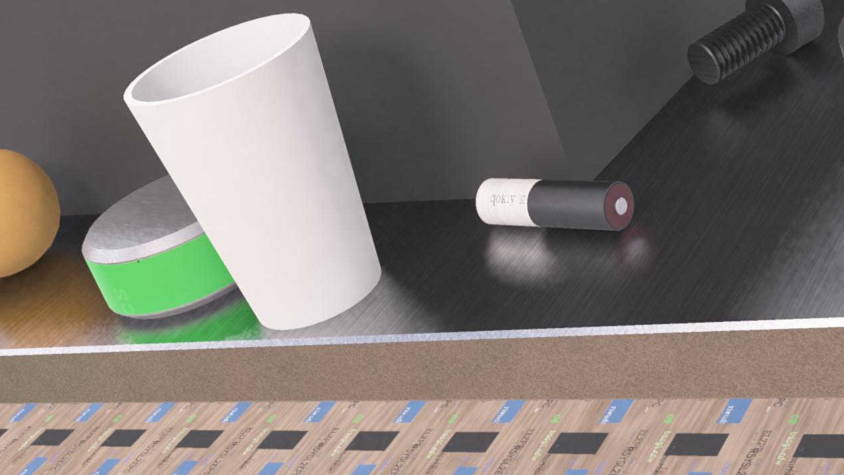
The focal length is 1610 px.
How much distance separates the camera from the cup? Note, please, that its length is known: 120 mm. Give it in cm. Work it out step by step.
True span = 12.0 cm (your figure)
Edges: (203, 38), (360, 299)
Span in pixels = √((360 − 203)² + (299 − 38)²) = 305 px
Depth = focal length × true span / span in pixels = 1610 × 12.0 / 305 = 63.3 cm
